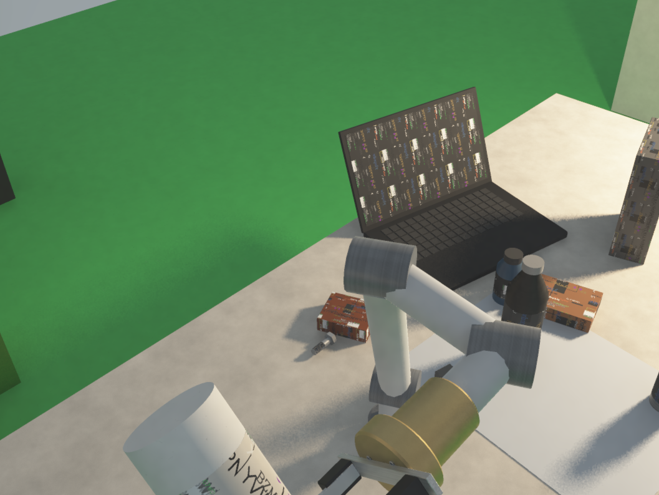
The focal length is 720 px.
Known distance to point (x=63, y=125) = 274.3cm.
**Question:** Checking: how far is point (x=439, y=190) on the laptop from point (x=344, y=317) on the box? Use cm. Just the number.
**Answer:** 30

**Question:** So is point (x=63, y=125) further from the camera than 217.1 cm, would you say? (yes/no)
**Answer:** yes

